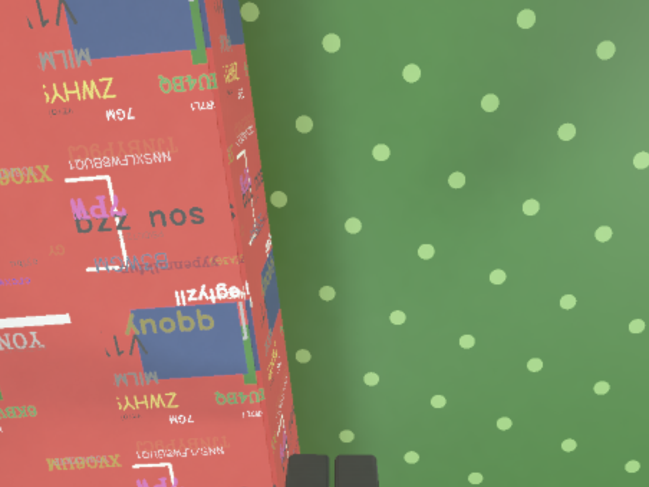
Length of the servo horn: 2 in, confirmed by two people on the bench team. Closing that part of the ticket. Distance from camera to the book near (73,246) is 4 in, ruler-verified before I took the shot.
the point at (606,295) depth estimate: 5 in
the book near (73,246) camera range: 4 in
